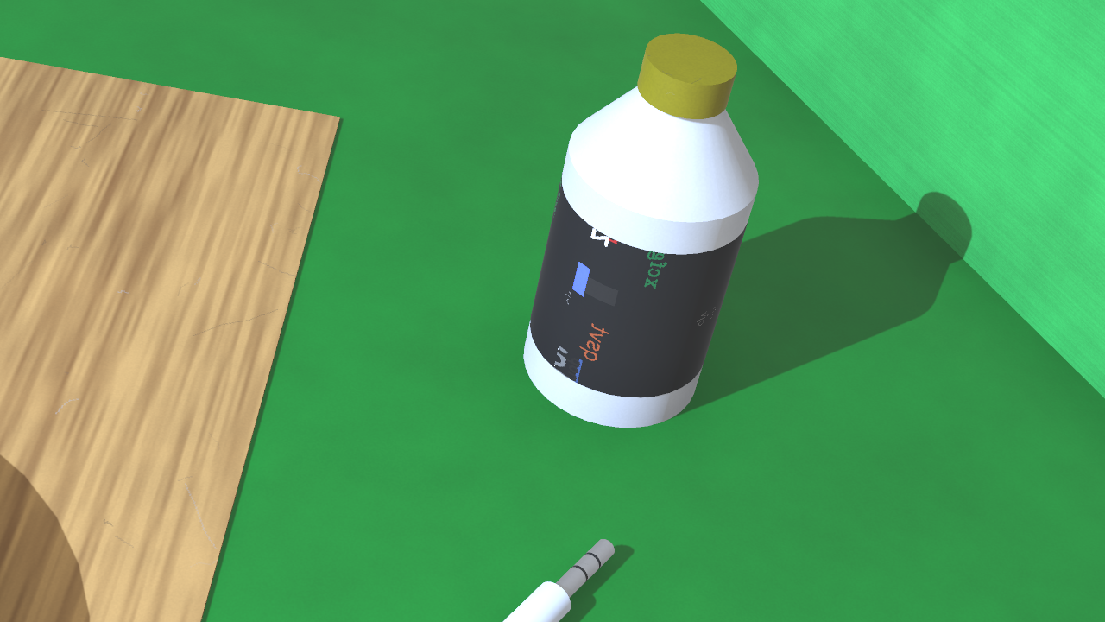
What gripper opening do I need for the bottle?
For the bottle, the width is 0.063 m.
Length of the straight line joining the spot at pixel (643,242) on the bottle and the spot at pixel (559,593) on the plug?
Taking depth into account, the spot at pixel (643,242) on the bottle and the spot at pixel (559,593) on the plug are 0.116 m apart.
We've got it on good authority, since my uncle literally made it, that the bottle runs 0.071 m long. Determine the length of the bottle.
Along its longest axis, the bottle measures 0.071 m.
